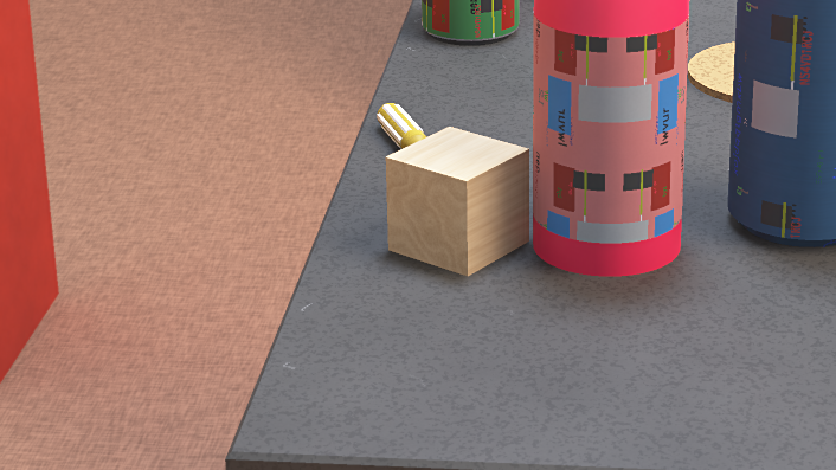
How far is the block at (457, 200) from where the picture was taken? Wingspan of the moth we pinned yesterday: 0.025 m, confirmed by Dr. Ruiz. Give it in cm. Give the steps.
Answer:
True span ~ 5.9 cm
Edge pixels: (387, 201), (528, 201)
Apparent span = 528 - 387 = 141 px
Focal length ~ 1980 px
Distance from the camera = focal length * true span / apparent span = 1980 * 5.9 / 141 = 82.9 cm
